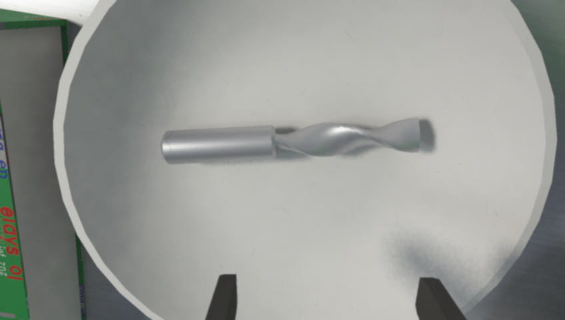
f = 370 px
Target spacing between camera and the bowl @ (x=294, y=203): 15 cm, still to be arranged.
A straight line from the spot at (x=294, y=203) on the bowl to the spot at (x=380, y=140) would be 4.4 cm long.
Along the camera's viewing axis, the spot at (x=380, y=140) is 11.9 cm out.
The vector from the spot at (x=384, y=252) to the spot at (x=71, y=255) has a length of 13.1 cm.
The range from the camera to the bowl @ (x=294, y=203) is 14.5 cm.
